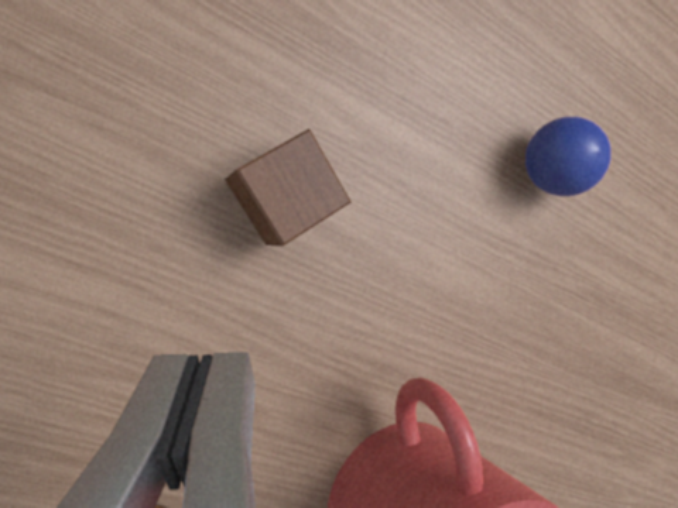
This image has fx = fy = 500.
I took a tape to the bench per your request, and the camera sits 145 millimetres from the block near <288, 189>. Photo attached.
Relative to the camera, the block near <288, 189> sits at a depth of 145 millimetres.
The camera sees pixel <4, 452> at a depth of 145 millimetres.
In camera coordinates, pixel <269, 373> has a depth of 171 millimetres.
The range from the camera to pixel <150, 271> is 157 millimetres.
